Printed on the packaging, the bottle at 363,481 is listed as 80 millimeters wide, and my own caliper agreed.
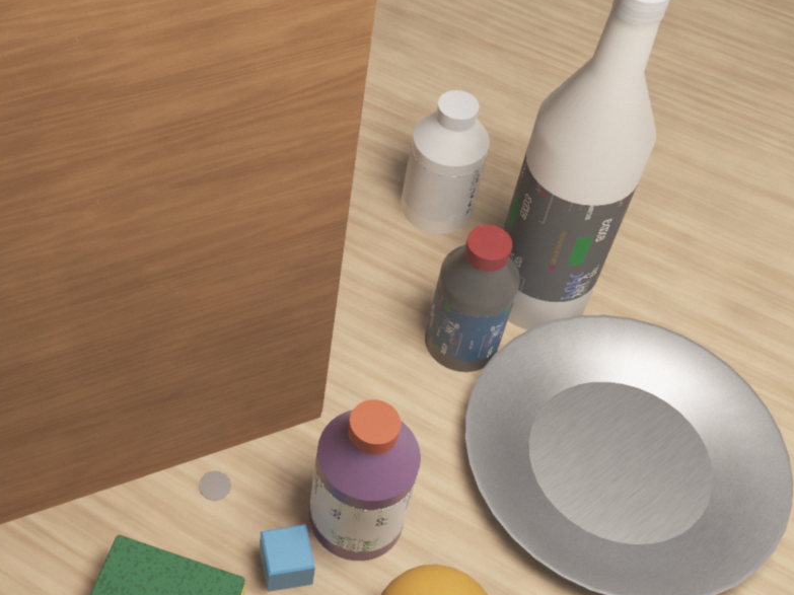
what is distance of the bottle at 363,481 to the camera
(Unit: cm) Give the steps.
True size = 8.0 cm (your figure)
Endpoints: (314, 470), (413, 490)
Apparent size = sqrt((413 - 314)^2 + (490 - 470)^2) = 101 px
Focal length ≈ 1190 px
Distance = focal length * true size / apparent size = 1190 * 8.0 / 101 = 94.3 cm
